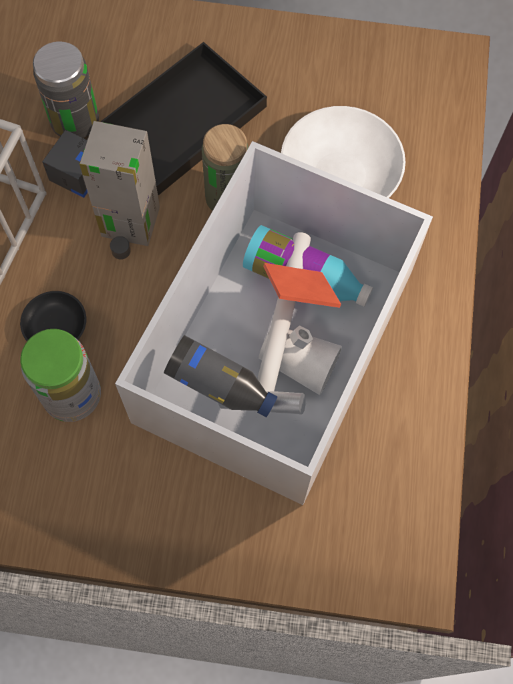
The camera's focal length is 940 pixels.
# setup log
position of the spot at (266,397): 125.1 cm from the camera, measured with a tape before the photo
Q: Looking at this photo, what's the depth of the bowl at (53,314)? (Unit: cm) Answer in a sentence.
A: The bowl at (53,314) is at a depth of 144.7 cm.
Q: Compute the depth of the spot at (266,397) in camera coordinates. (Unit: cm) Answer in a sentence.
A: The spot at (266,397) is at a depth of 125.1 cm.
